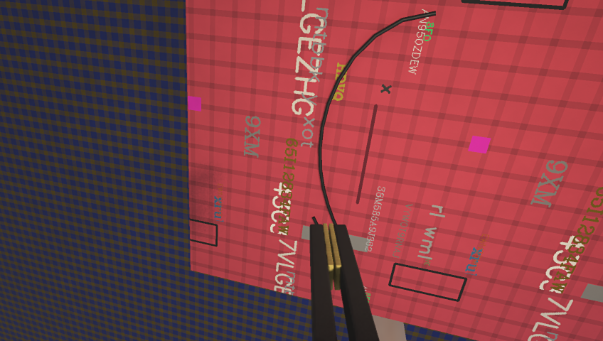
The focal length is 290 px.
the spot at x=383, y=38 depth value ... 313 millimetres
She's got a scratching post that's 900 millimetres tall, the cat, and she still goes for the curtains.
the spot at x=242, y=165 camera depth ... 394 millimetres
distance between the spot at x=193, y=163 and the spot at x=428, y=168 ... 313 millimetres
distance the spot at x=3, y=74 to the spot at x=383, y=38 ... 1773 millimetres
